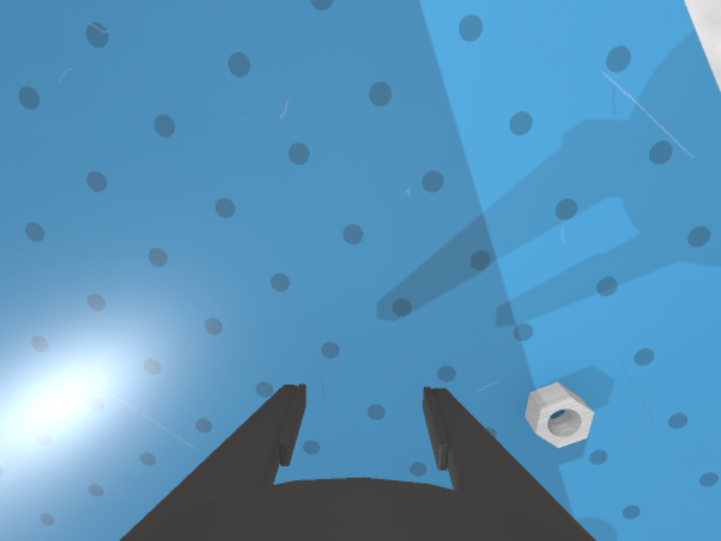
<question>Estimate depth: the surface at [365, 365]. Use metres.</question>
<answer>Maybe 0.139 m.</answer>
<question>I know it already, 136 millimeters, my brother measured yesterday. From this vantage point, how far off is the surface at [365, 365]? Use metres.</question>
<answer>The depth is 0.136 m.</answer>
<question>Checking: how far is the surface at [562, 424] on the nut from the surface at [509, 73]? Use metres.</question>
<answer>I get 0.127 m.</answer>
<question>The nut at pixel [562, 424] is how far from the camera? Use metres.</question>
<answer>Depth: 0.134 m.</answer>
